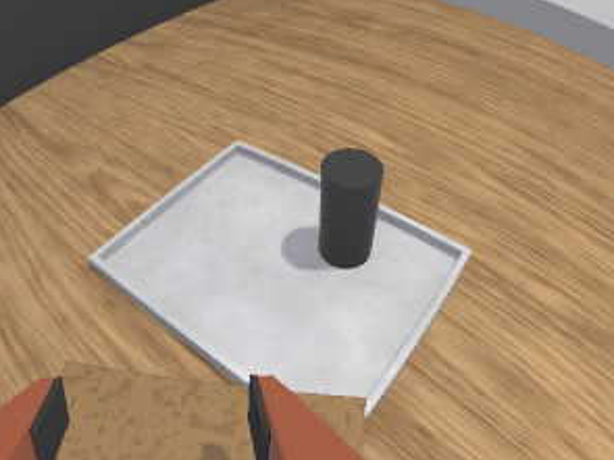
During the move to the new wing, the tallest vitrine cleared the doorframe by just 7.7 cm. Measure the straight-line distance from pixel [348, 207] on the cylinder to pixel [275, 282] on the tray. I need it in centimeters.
Roughly 7 cm.
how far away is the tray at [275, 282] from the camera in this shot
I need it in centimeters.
The camera is 28.8 cm from the tray at [275, 282].
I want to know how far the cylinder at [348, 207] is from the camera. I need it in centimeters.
25.6 cm.
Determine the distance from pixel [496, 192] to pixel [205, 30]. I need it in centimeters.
roughly 44.2 cm
